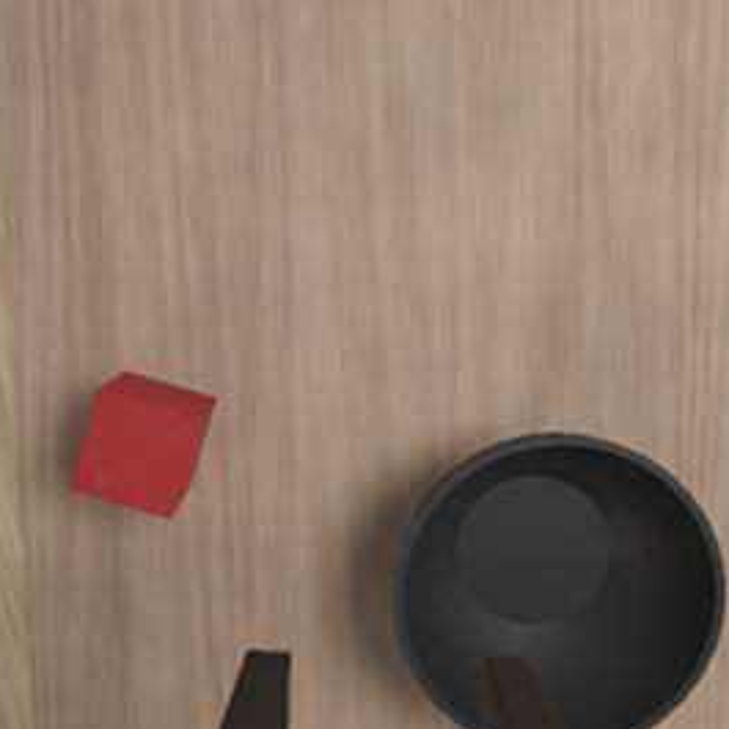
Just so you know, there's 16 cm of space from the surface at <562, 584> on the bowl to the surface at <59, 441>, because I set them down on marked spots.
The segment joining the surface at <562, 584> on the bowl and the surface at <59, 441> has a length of 16 cm.
